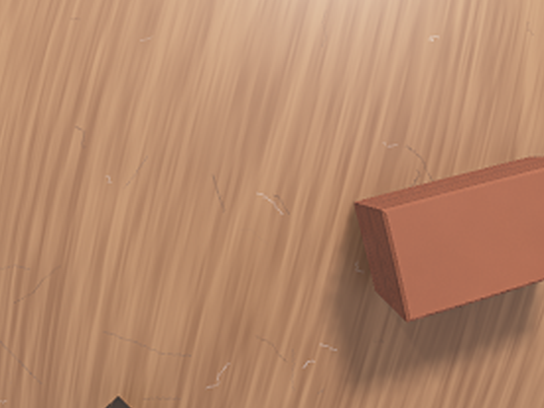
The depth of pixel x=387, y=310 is 0.214 metres.
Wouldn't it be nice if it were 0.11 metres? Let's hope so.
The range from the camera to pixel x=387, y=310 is 0.214 metres.
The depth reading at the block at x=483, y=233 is 0.163 metres.
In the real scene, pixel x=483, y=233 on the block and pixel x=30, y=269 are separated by 0.167 metres, point to point.
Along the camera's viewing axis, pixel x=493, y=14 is 0.21 metres out.
